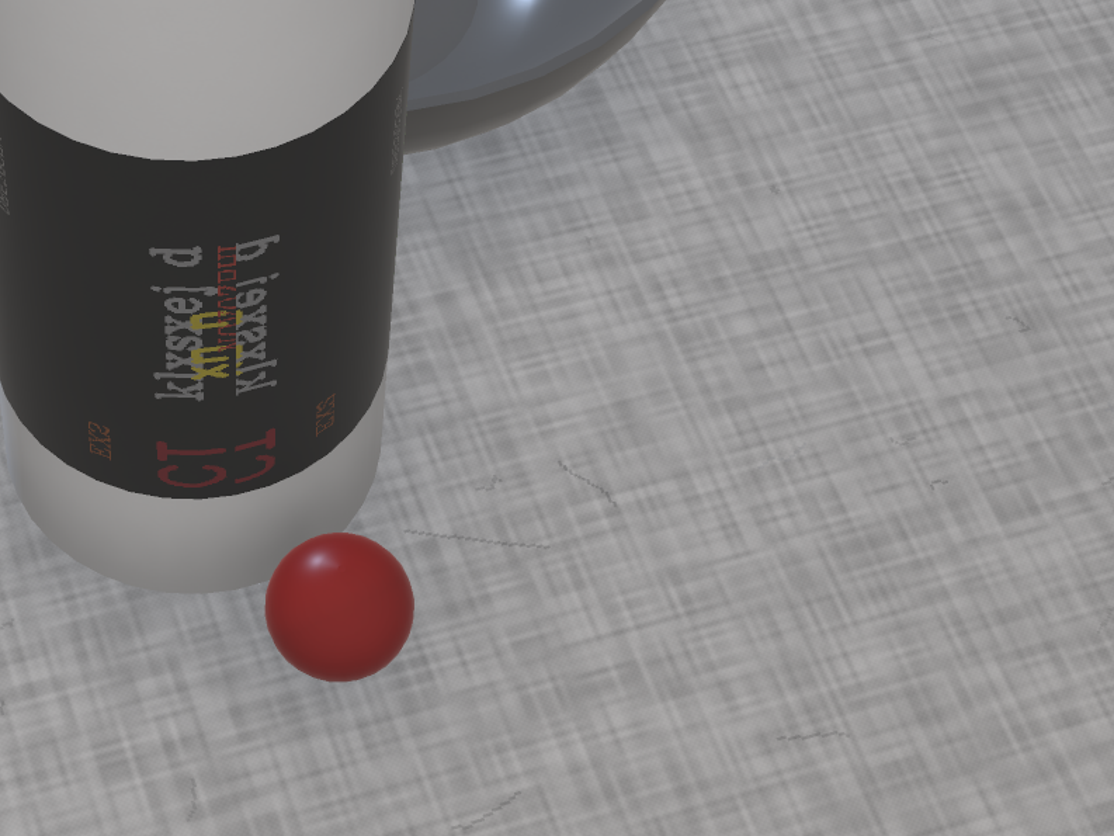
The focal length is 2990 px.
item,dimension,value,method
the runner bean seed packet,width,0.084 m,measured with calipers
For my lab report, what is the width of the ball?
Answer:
0.032 m
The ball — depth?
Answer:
0.64 m
